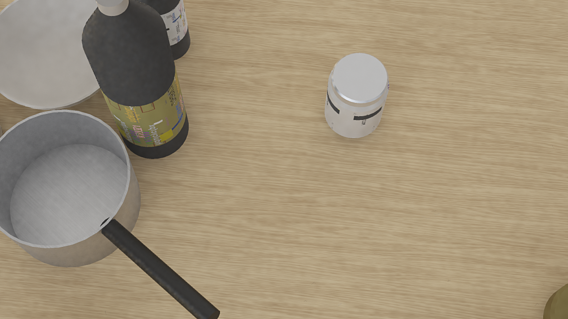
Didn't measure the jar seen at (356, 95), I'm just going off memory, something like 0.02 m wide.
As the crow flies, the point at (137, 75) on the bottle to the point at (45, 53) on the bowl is 0.31 m.
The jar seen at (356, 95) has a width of 0.07 m.
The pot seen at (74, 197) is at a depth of 1.02 m.
